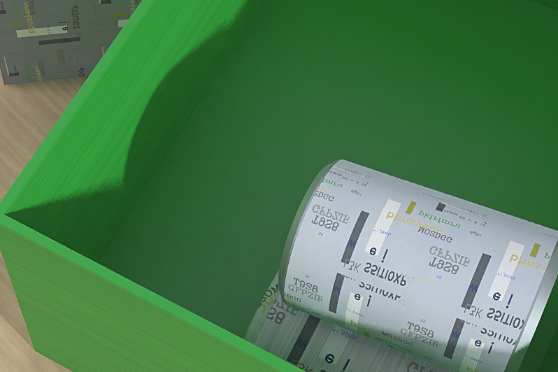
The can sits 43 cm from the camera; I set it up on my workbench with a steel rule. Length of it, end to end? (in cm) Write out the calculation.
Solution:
Depth = 43.0 cm, as given
Edge pixels: (294, 217), (540, 315)
Size in the image = √((540 - 294)² + (315 - 217)²) = 265 px
Focal length ≈ 920 px
True size = depth · size in the image / focal length = 43.0 · 265 / 920 = 12.4 cm
